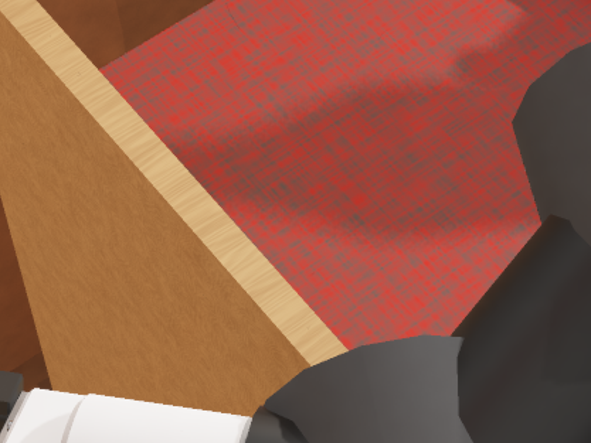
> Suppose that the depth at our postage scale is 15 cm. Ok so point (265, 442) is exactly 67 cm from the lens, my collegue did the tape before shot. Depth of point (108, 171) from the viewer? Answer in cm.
99.7 cm
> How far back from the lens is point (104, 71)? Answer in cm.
118.9 cm
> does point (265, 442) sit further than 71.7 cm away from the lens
No
